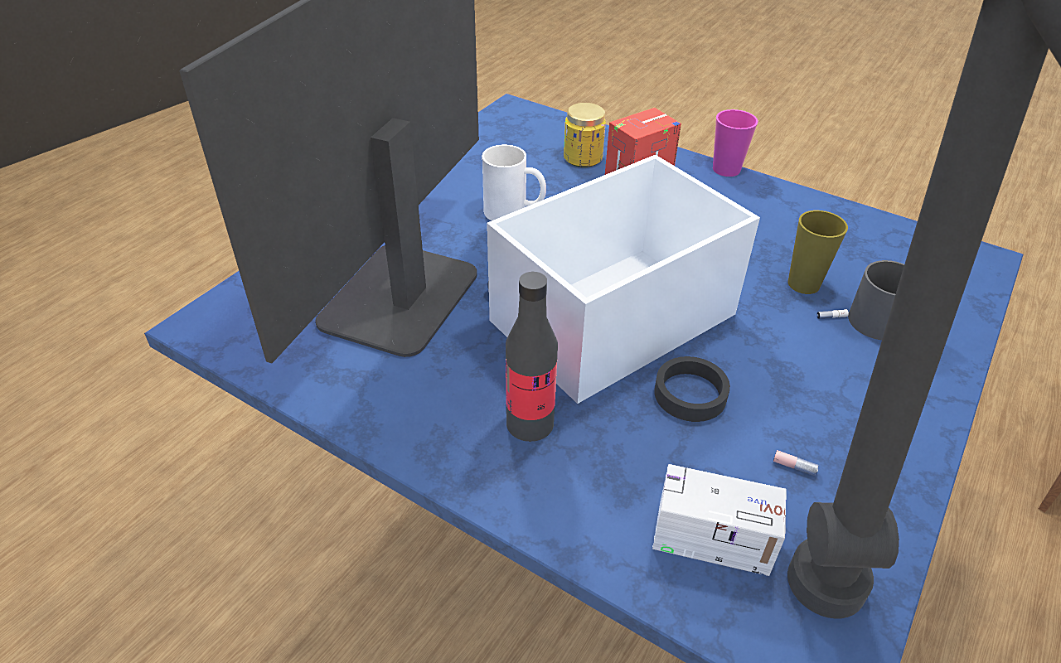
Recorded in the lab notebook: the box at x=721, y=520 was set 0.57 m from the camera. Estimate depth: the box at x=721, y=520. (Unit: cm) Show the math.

Depth ~ 57.0 cm (as stated)
There's nothing to calculate: the depth is 57.0 cm.
